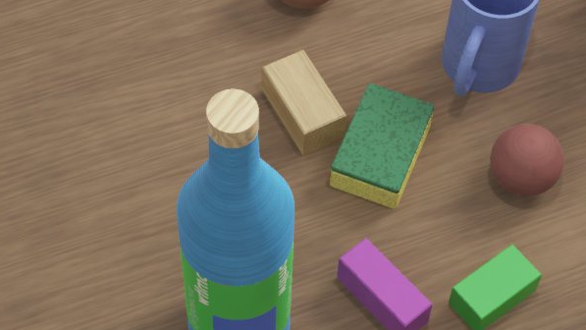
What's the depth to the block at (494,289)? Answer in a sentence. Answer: In camera coordinates, the block at (494,289) has a depth of 1.031 meters.
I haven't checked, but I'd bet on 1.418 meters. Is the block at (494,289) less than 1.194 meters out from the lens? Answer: yes
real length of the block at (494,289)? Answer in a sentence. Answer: Along its longest axis, the block at (494,289) measures 0.066 meters.
